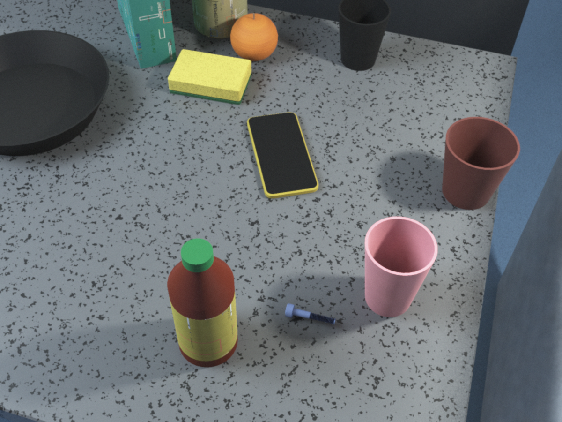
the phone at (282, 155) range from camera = 96.8 cm.
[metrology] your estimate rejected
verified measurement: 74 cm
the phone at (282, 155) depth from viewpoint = 74 cm.
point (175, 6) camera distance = 90.6 cm.
